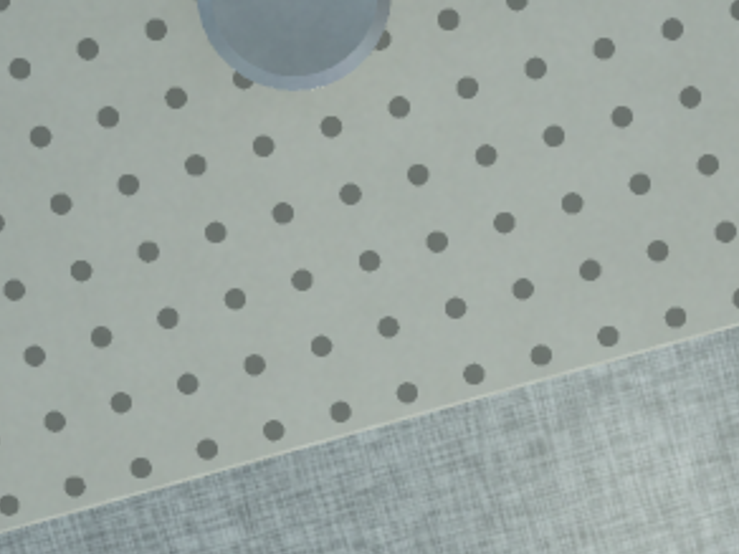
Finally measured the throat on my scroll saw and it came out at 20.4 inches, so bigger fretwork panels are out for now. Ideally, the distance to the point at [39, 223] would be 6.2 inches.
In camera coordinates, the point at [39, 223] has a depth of 19.2 inches.
